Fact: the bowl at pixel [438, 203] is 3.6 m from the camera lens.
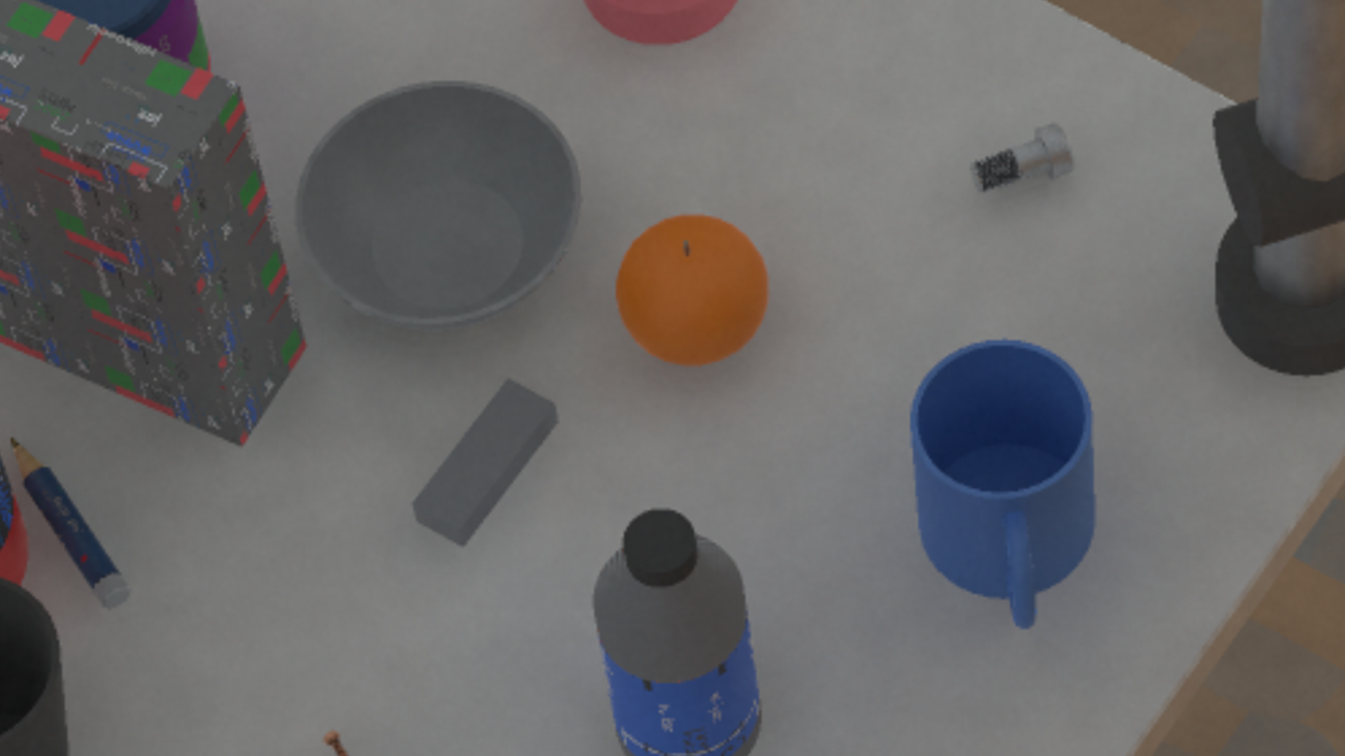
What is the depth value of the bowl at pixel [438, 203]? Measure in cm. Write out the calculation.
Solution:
Depth ≈ 360.0 cm (given)
No estimate is needed, so the answer is 360.0 cm.
